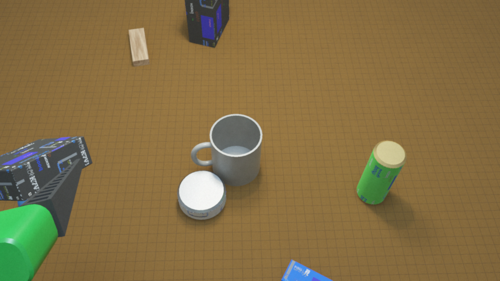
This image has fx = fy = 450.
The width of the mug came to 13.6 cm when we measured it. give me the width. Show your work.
Real size = 13.6 cm (your figure)
Answer: 13.6 cm
